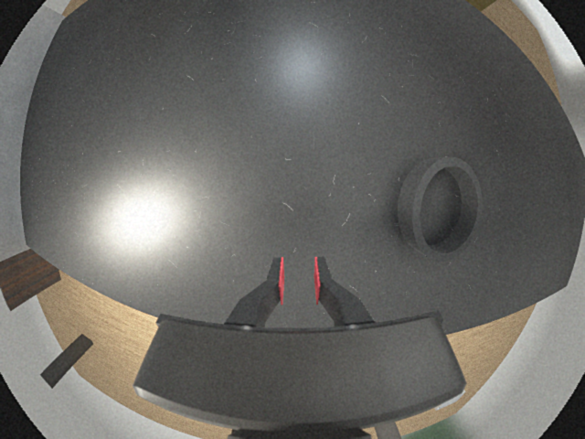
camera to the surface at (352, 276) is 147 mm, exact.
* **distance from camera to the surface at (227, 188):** 133 mm.
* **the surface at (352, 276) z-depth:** 147 mm.
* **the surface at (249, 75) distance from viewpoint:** 117 mm.
